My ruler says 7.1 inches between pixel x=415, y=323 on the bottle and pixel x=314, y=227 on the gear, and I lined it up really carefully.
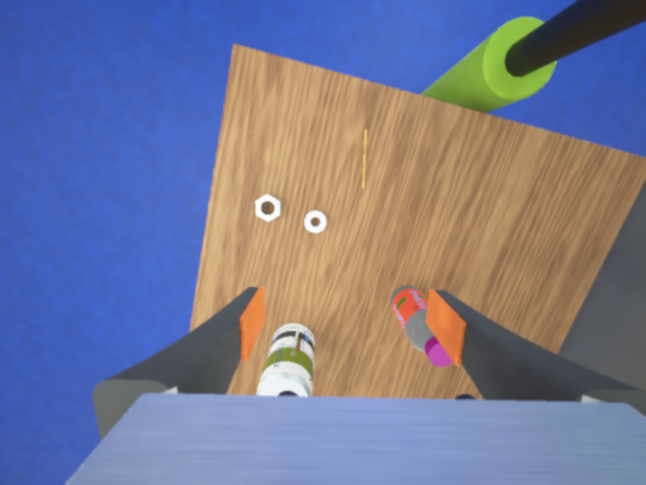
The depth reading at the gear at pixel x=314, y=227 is 15.5 inches.
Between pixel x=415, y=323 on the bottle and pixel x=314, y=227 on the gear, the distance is 7.1 inches.
